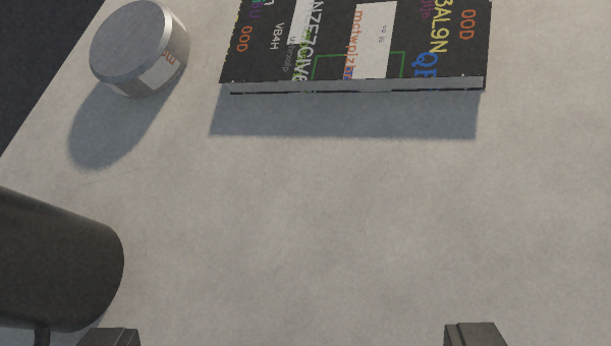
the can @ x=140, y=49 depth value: 0.417m
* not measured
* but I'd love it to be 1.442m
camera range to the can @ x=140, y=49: 0.417m
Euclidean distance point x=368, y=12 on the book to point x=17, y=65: 1.62m
